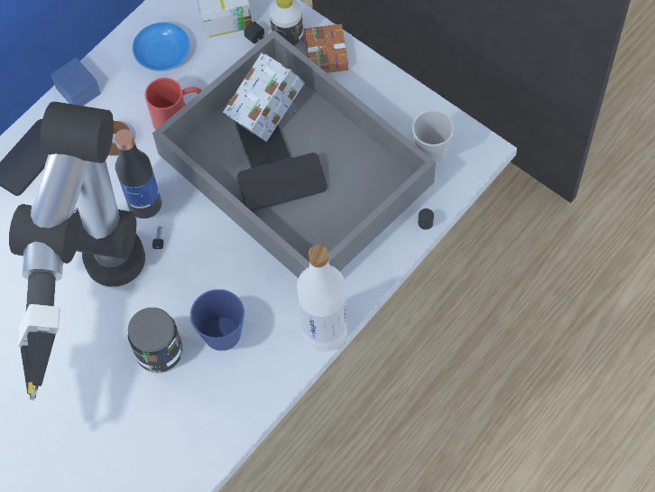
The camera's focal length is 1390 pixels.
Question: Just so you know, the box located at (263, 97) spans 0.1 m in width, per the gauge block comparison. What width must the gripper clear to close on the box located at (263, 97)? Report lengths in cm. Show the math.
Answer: Actual size = 10.0 cm (from the question)
So the width is 10.0 cm.
